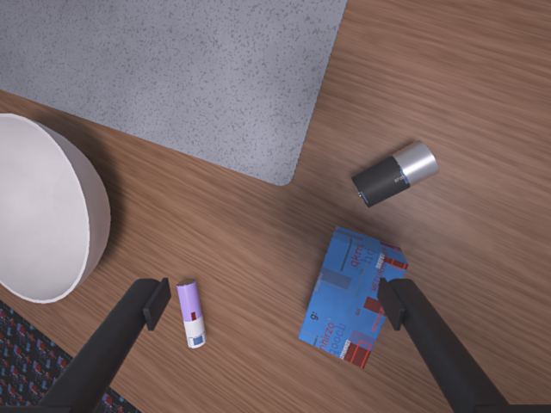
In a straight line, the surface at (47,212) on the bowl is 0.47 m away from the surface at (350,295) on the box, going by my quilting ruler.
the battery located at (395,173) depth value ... 0.22 m
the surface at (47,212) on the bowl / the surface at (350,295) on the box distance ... 0.47 m
